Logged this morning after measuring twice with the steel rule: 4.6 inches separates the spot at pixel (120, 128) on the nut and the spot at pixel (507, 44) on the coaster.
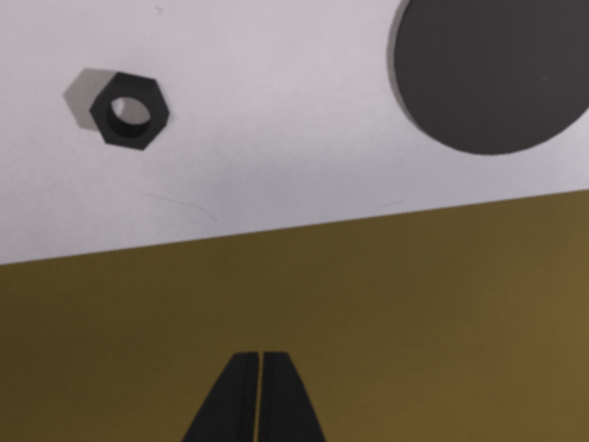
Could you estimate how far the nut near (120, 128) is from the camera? About 8.2 inches.
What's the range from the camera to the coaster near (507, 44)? About 8 inches.
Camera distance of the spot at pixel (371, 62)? About 8.1 inches.
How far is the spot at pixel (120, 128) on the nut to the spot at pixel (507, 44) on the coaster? 4.6 inches.
